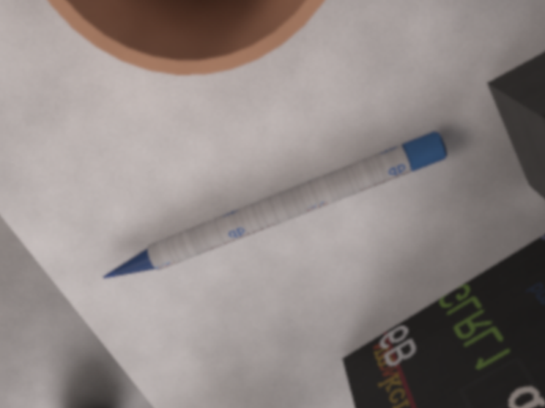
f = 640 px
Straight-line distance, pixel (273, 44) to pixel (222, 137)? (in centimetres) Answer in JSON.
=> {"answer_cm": 10.1}
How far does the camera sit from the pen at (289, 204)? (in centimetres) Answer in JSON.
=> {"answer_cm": 23.1}
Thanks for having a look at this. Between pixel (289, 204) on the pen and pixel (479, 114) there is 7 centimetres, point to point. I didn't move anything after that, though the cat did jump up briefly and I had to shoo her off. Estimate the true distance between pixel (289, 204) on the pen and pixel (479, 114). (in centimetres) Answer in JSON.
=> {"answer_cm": 7}
